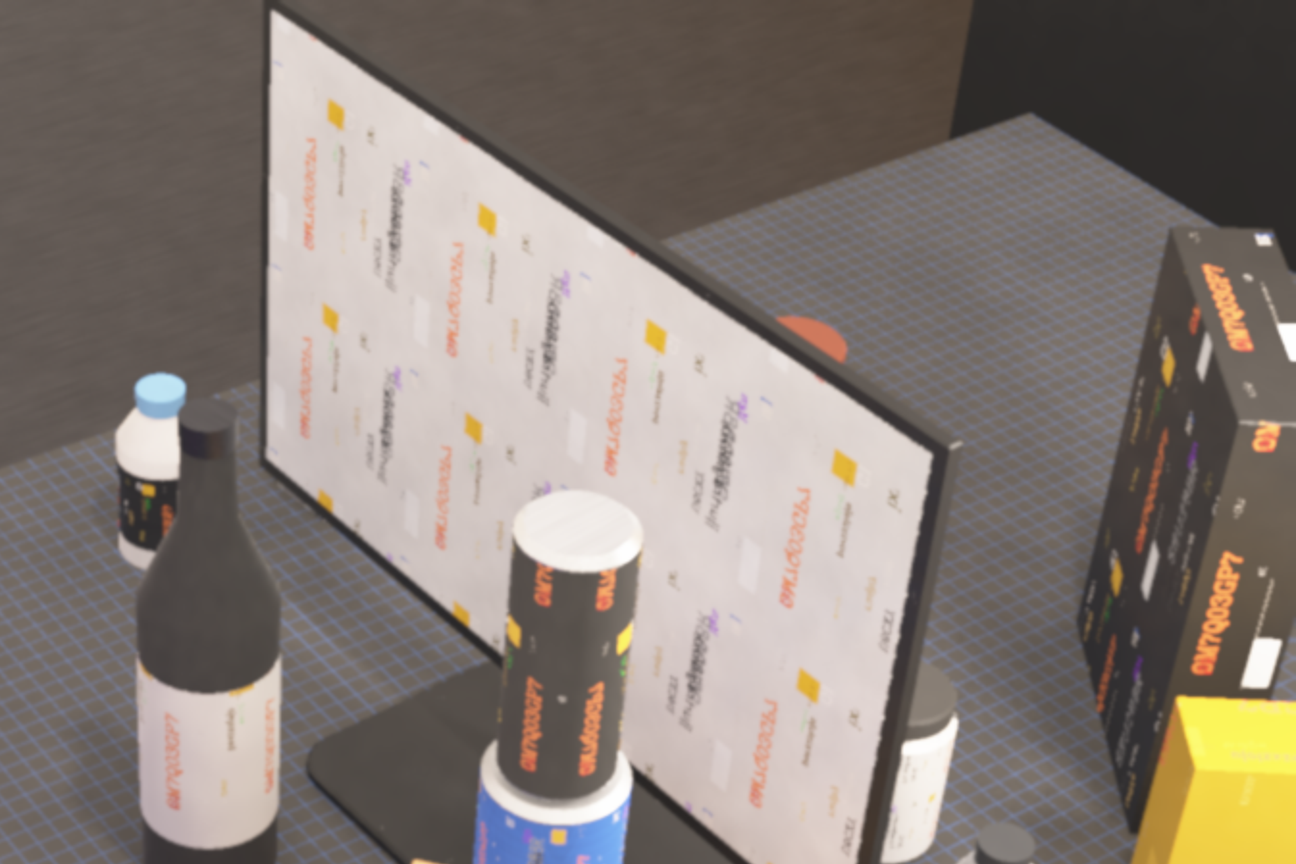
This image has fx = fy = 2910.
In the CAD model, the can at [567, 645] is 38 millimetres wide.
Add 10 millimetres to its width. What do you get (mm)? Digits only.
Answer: 48
